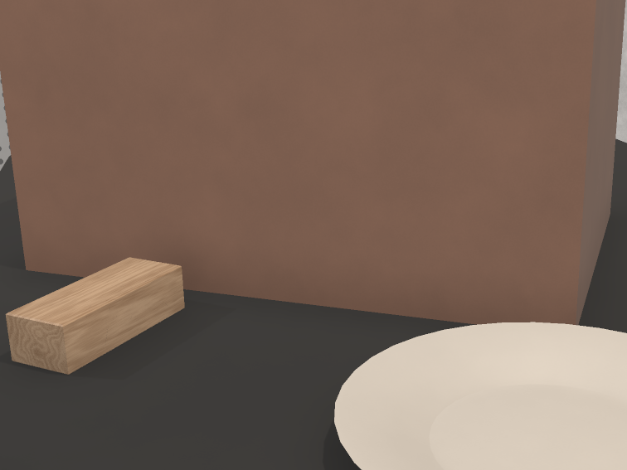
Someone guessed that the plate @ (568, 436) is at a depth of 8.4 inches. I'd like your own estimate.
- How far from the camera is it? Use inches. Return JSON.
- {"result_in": 15.7}
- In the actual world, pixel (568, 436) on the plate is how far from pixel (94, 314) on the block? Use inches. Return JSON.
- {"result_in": 10.1}
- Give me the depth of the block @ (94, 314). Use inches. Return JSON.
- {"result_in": 19.5}
